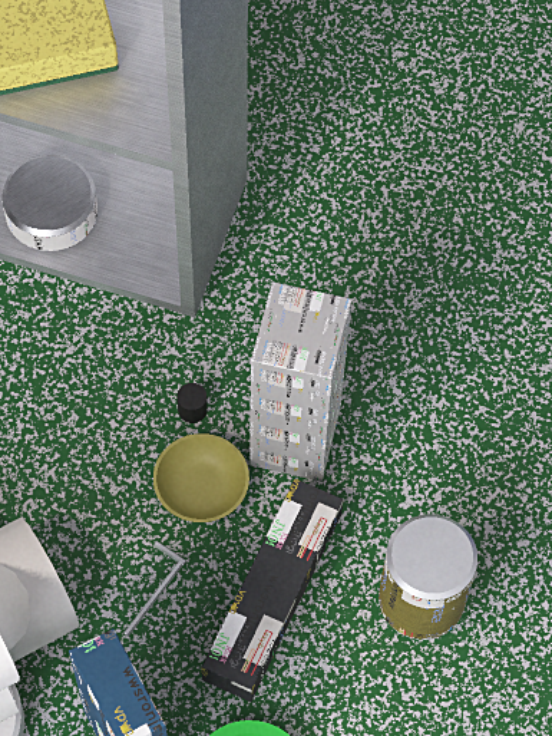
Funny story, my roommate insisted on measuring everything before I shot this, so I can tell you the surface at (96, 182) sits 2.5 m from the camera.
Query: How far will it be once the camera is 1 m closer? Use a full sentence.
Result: That comes to 1.5 m.
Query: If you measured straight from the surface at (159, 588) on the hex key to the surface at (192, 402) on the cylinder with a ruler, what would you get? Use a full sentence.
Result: The straight-line distance between the surface at (159, 588) on the hex key and the surface at (192, 402) on the cylinder is 0.22 m.
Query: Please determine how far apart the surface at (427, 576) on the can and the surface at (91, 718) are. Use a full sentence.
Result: Measured in 3D, the distance from the surface at (427, 576) on the can to the surface at (91, 718) is 0.39 m.
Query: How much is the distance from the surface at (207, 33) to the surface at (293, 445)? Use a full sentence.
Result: Taking depth into account, the surface at (207, 33) and the surface at (293, 445) are 0.49 m apart.
